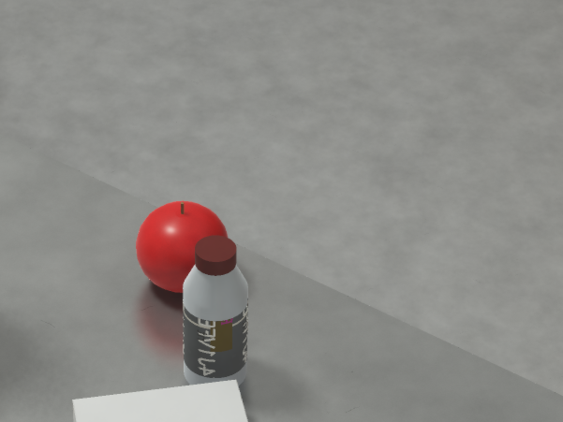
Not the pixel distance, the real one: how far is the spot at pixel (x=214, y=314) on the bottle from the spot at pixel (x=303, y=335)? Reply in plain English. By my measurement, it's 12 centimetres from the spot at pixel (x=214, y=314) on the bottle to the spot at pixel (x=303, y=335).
I get 12 centimetres.
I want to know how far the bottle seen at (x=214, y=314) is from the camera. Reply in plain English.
The depth is 152 centimetres.
